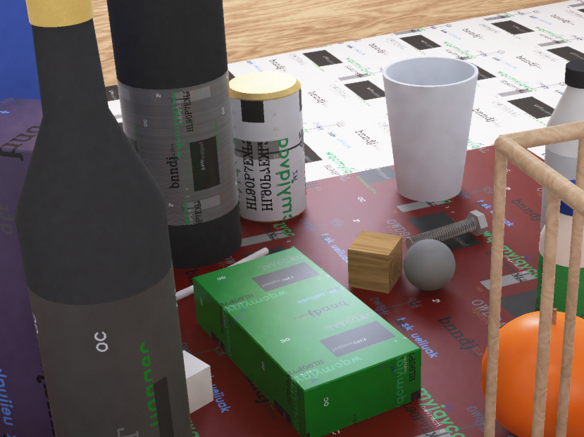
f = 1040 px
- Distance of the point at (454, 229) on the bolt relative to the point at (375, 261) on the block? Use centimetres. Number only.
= 10.3
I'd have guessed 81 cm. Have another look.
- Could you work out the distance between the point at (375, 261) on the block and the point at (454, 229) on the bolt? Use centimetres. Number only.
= 10.3
